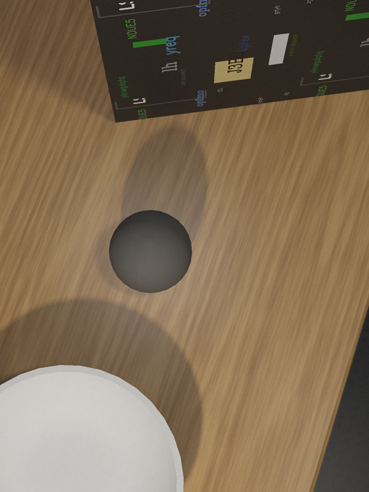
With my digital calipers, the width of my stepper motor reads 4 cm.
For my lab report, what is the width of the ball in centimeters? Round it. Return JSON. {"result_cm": 4}
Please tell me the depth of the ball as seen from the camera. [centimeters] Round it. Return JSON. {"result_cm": 42}
